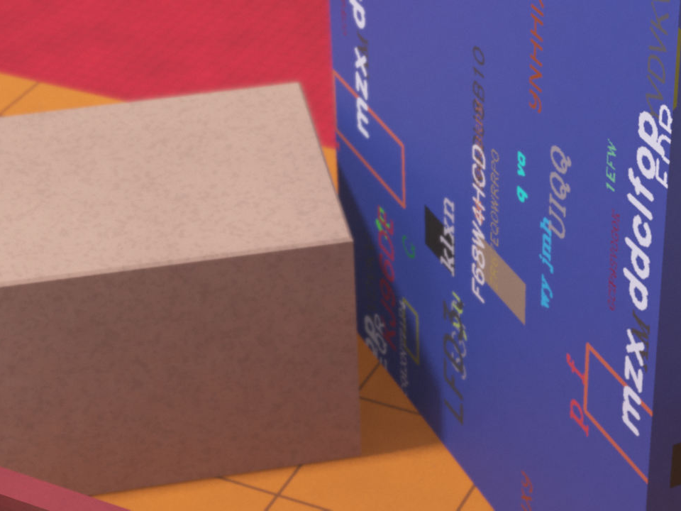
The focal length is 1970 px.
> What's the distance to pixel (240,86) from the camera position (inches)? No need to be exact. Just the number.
89
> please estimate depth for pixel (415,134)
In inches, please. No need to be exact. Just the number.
19
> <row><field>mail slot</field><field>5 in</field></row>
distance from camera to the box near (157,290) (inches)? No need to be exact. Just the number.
18
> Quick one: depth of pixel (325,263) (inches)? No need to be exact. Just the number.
19
